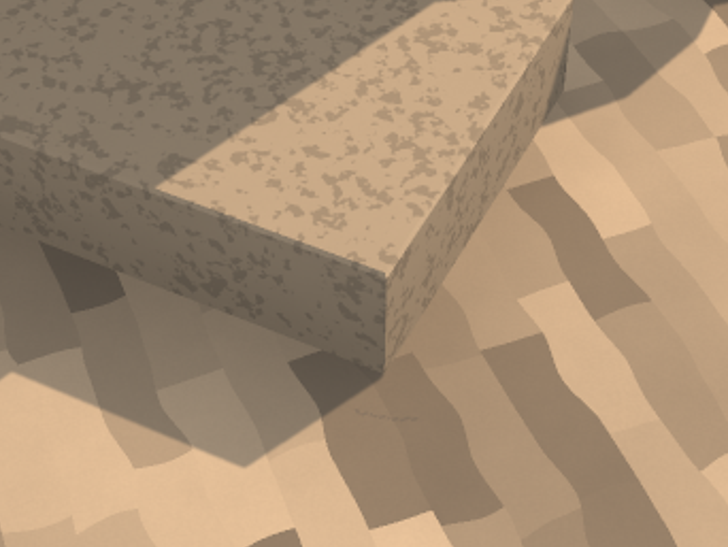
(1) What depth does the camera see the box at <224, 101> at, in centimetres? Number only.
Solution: 39.2
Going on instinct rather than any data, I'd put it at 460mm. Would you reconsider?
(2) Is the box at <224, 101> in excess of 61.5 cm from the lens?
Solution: No.
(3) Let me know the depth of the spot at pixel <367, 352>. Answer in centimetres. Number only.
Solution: 37.7
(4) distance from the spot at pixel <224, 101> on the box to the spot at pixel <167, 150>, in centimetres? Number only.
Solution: 1.9
